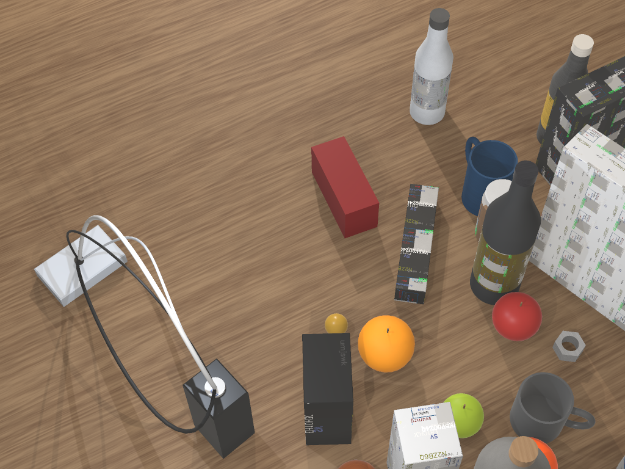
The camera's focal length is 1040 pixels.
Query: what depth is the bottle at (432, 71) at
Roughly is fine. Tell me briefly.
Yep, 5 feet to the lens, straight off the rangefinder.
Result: In camera coordinates, the bottle at (432, 71) has a depth of 5 feet.
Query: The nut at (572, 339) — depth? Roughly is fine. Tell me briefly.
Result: Seen from the camera, the nut at (572, 339) lies at a depth of 5 feet.
